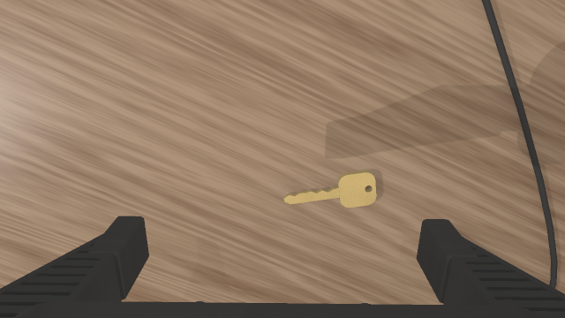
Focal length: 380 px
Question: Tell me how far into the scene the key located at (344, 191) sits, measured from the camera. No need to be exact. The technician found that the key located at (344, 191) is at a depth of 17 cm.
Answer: 17 cm

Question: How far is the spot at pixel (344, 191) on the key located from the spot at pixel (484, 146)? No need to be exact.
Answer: 6 cm

